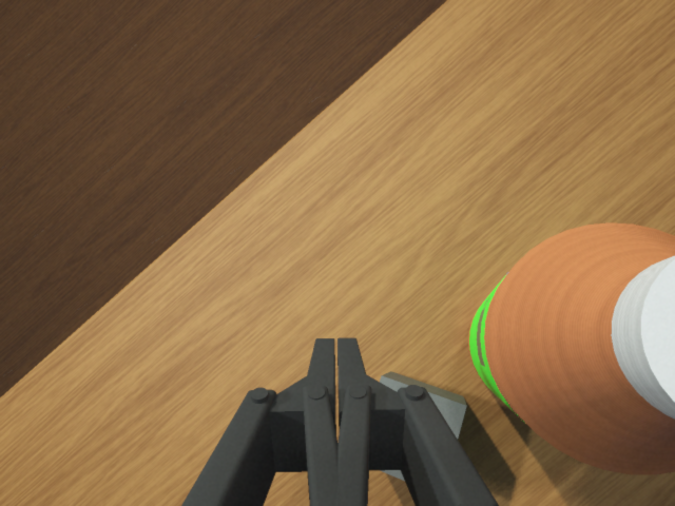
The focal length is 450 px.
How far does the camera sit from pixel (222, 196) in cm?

Approx. 104.1 centimeters

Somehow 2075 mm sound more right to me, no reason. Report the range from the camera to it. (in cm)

Approx. 104.1 centimeters

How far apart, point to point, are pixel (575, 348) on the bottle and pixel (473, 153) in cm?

Approx. 19 centimeters

